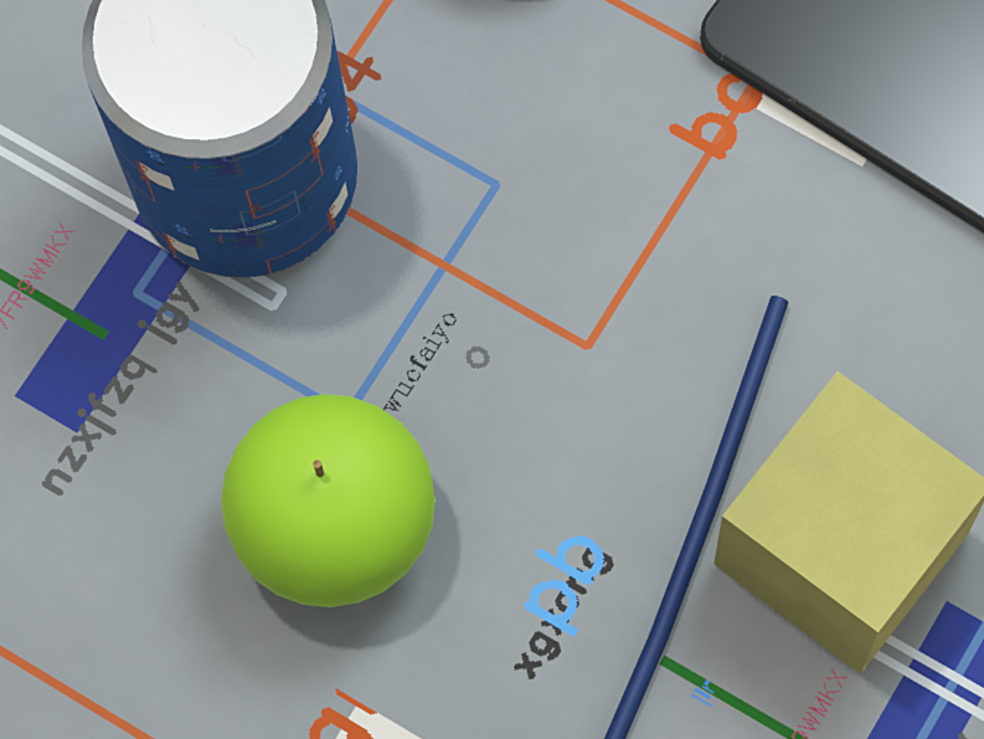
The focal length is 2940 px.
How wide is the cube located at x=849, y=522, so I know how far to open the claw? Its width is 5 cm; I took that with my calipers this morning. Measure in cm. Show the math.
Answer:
Physical size = 5.0 cm (your figure)
Answer: 5.0 cm
